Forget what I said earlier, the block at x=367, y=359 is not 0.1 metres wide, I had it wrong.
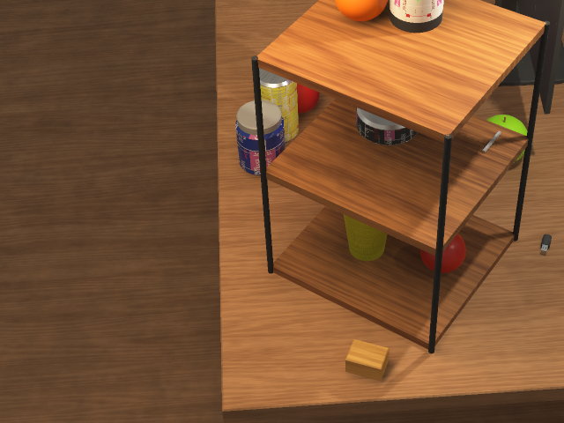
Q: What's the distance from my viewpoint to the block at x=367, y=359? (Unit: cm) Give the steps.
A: Real size ≈ 5.1 cm
Opposite edges: (347, 354), (386, 365)
Apparent size = √((386 − 347)² + (365 − 354)²) = 41 px
Focal length ≈ 1160 px
Distance = focal length × real size ÷ apparent size = 1160 × 5.1 ÷ 41 = 144.3 cm
